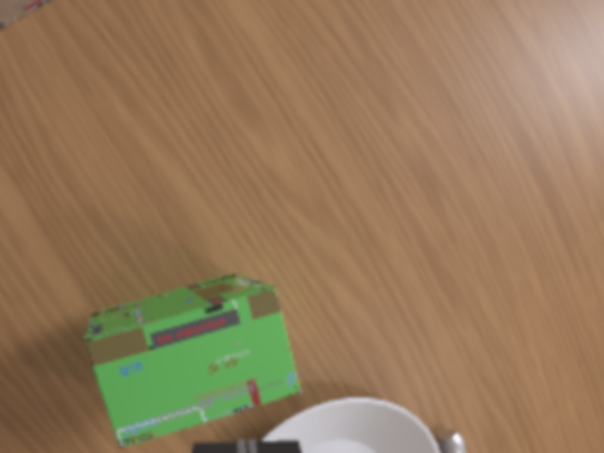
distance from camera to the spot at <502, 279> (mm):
425
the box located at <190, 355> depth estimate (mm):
248
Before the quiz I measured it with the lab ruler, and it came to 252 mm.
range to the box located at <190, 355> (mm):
252
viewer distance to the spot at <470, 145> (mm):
424
